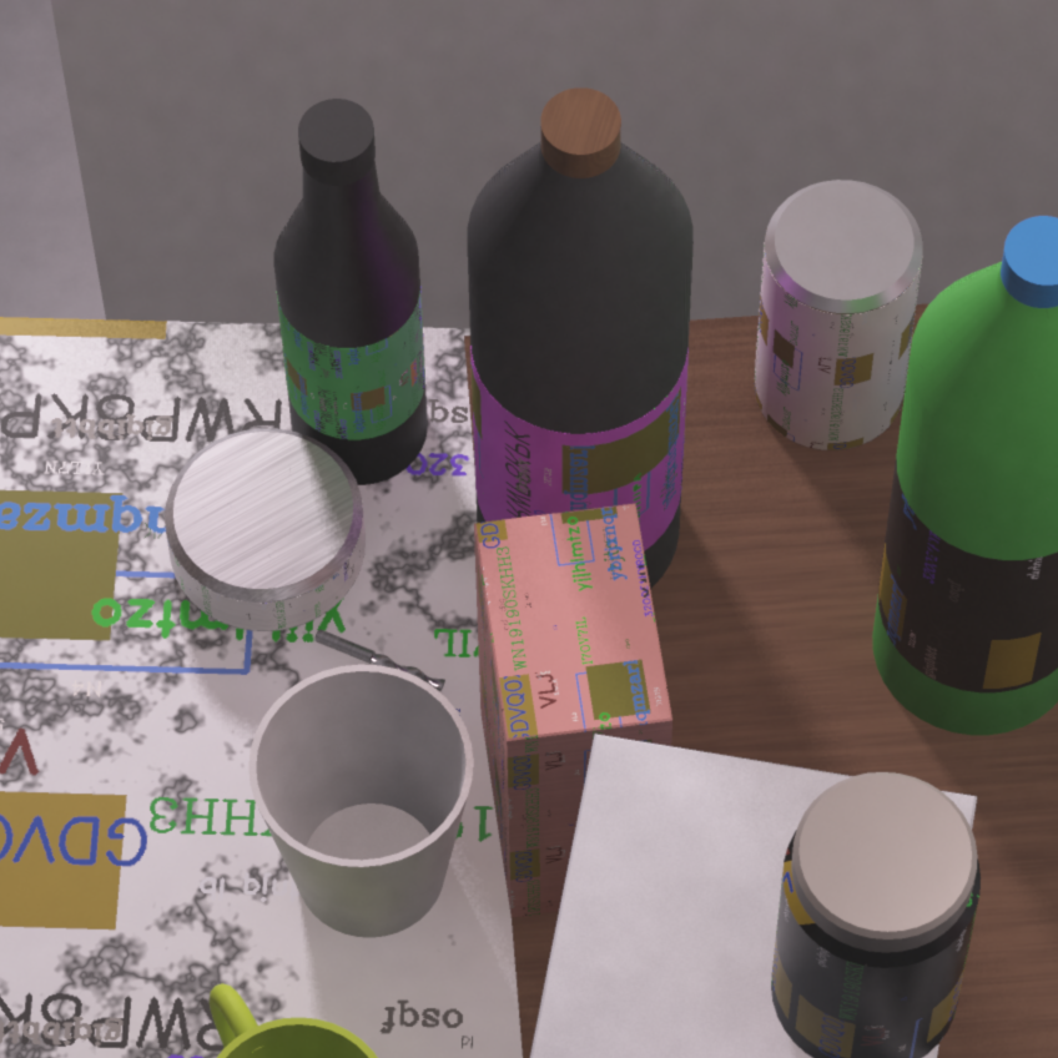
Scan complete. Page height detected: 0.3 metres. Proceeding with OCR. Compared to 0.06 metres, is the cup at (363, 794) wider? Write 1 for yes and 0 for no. 1
